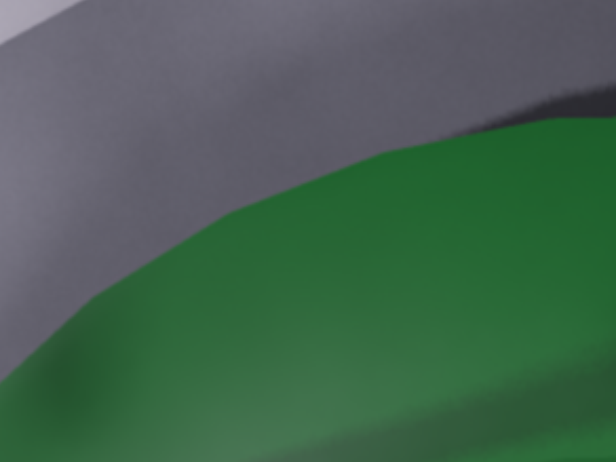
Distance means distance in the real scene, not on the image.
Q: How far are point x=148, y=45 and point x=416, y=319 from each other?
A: As the crow flies, point x=148, y=45 to point x=416, y=319 is 5.4cm.
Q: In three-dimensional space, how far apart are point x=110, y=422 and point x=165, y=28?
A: As the crow flies, point x=110, y=422 to point x=165, y=28 is 5.6cm.
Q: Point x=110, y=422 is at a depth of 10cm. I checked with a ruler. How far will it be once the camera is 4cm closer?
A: It works out to 6cm.
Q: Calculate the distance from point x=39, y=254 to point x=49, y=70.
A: Taking depth into account, point x=39, y=254 and point x=49, y=70 are 2.7cm apart.
